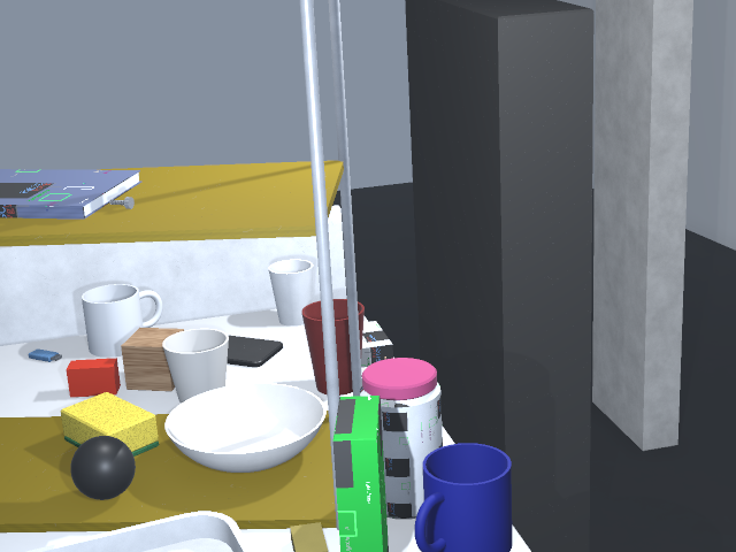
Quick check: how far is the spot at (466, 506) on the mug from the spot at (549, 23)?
132.2 cm
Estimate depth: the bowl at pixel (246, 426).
139.7 cm
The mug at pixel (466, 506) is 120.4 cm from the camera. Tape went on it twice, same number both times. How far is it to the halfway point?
60.2 cm
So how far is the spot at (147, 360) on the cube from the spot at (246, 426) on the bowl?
22.8 cm
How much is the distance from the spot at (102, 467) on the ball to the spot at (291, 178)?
38.7 cm
